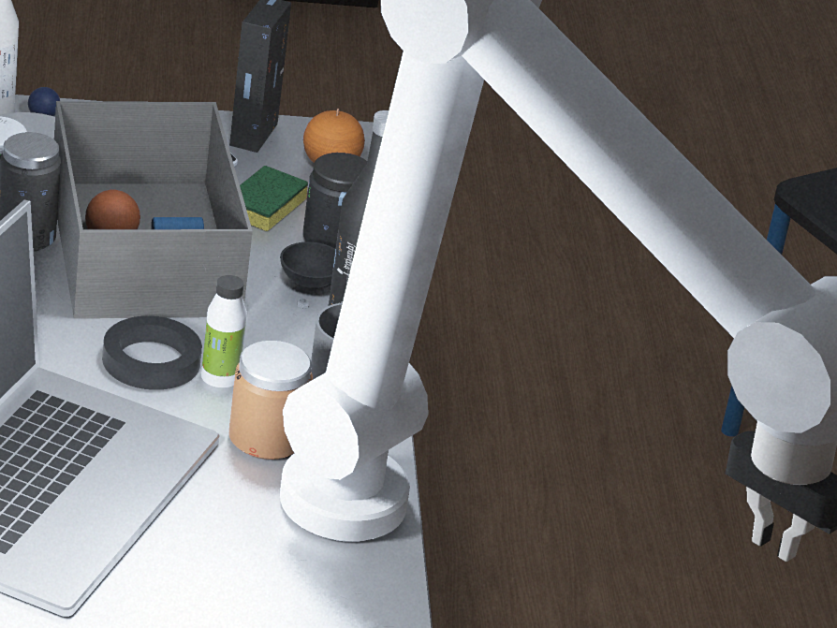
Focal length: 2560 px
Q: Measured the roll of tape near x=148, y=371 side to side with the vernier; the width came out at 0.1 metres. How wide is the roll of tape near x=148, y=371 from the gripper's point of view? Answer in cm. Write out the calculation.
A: True size = 10.0 cm (your figure)
Answer: 10.0 cm
